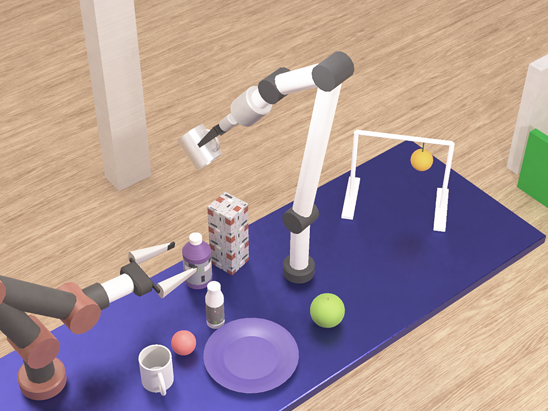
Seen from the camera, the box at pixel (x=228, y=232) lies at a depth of 7.7 ft.
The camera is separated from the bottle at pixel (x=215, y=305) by 7.4 ft.
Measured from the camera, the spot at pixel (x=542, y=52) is 14.4 ft away.
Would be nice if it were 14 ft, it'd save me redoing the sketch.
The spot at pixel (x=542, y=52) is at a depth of 14.4 ft.
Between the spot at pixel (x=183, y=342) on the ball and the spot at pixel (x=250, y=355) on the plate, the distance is 0.5 ft.
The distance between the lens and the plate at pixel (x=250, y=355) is 7.4 ft.
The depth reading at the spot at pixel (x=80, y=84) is 13.8 ft.
